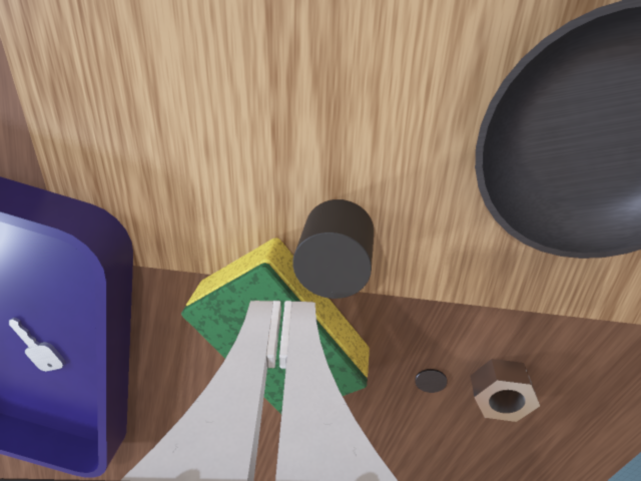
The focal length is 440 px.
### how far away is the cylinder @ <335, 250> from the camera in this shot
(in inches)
It's 7.9 inches away.

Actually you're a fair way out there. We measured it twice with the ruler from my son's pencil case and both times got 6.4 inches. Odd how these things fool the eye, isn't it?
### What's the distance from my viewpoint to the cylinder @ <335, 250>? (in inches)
The stated value is 6.4 inches.

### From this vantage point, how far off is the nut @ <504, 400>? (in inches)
It's 8.7 inches away.

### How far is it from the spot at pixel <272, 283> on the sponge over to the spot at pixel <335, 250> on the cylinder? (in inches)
I get 1.3 inches.

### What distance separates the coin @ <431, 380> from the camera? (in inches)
Depth: 8.9 inches.

